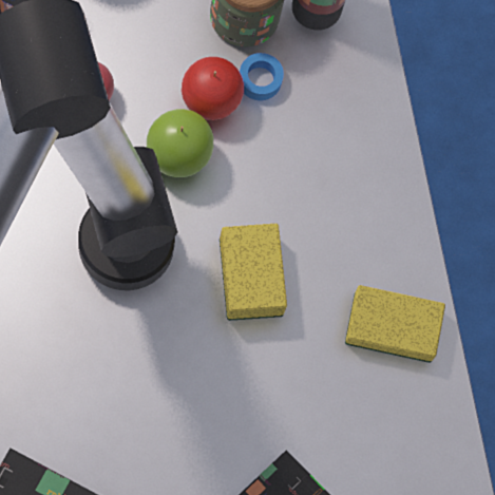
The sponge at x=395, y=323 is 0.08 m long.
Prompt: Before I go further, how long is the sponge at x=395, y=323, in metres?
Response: 0.08 m

